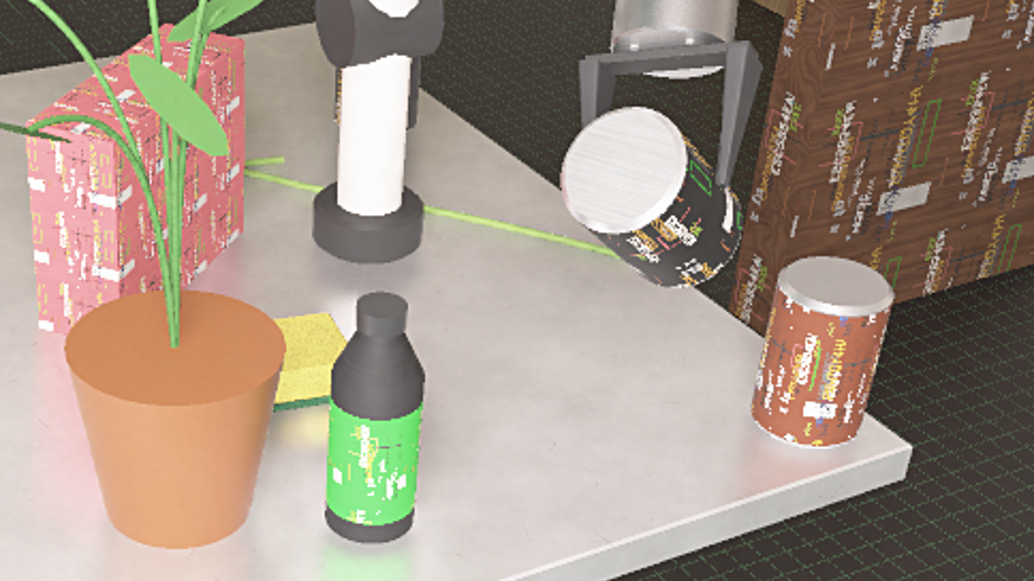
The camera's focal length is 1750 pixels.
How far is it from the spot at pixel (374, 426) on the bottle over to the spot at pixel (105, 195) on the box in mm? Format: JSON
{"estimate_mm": 282}
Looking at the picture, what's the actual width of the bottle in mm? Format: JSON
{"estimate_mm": 53}
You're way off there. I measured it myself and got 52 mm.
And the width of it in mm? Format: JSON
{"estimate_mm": 52}
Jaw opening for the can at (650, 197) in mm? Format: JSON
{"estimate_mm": 68}
